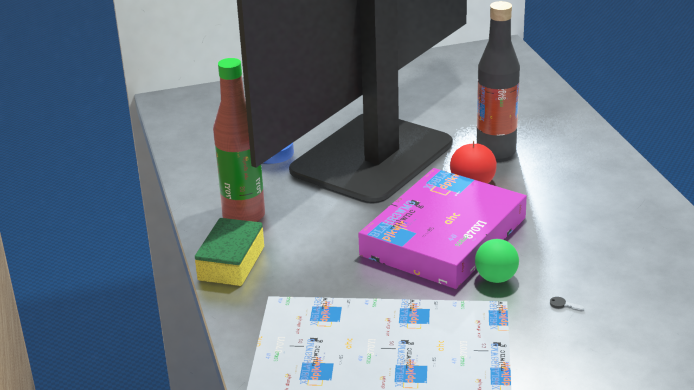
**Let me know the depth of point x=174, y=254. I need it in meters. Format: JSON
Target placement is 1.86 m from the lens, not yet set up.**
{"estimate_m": 2.18}

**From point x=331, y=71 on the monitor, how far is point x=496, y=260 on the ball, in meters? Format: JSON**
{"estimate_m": 0.36}

